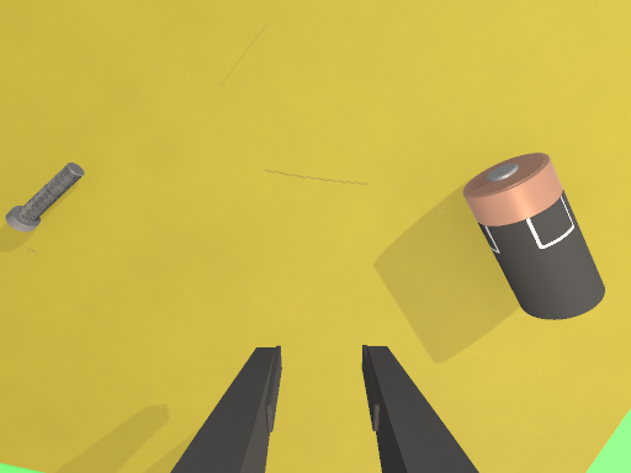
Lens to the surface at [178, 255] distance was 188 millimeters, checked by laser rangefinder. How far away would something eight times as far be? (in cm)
150.4 cm
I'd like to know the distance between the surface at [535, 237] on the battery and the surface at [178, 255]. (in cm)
17 cm
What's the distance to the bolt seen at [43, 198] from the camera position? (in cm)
16.9 cm
